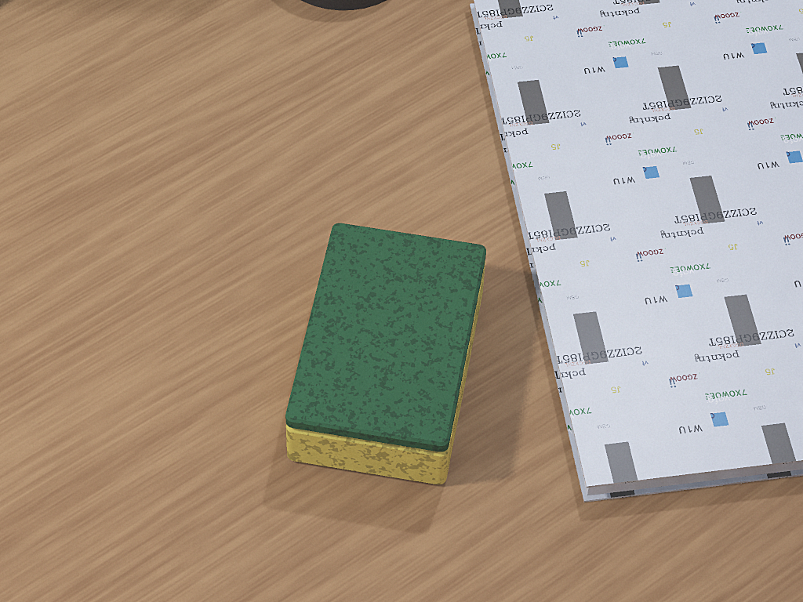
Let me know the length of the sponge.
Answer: 9.3cm
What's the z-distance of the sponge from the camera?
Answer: 80.7cm
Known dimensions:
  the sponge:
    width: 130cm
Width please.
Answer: About 6cm, going by the photo. Is 130cm a typo?
